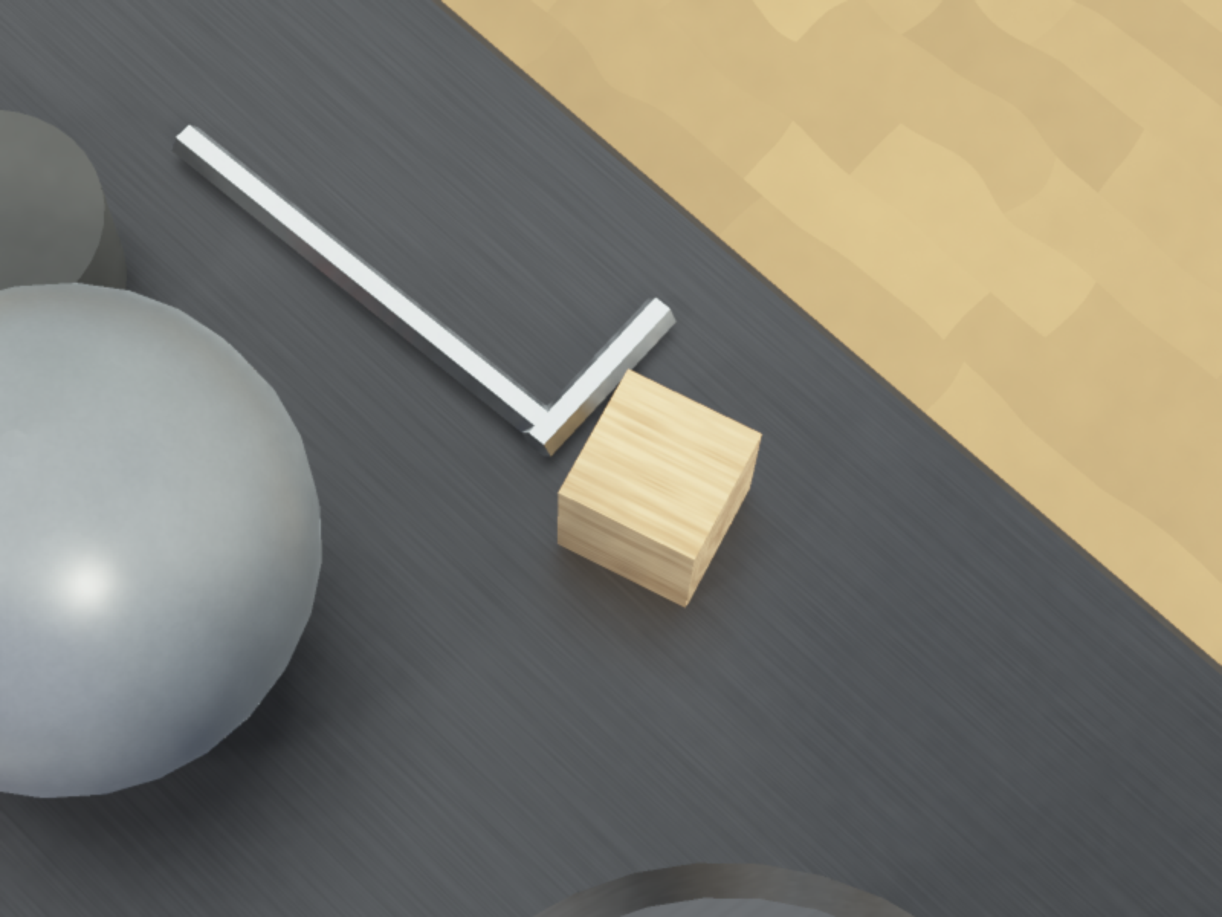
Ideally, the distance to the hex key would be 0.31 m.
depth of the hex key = 0.367 m.
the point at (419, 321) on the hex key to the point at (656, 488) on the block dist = 0.05 m.
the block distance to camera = 0.341 m.
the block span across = 0.024 m.
